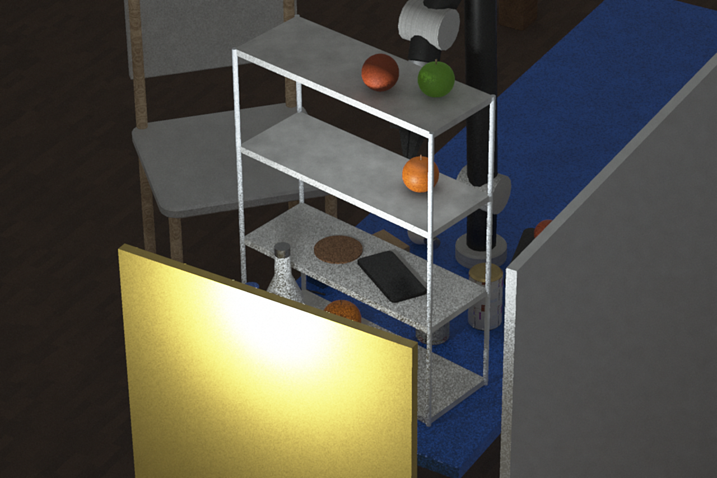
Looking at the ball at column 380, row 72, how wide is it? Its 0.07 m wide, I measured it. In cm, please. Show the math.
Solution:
Physical size = 7.0 cm (your figure)
No estimate is needed, so the answer is 7.0 cm.
